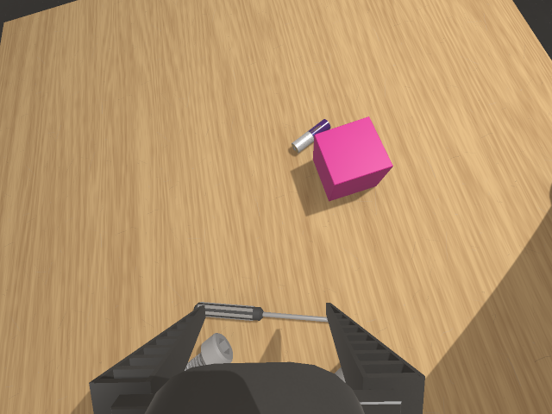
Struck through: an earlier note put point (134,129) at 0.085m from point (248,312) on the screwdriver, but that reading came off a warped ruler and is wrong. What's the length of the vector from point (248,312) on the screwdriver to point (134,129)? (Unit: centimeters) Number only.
29

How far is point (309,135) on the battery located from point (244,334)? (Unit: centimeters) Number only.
23.2

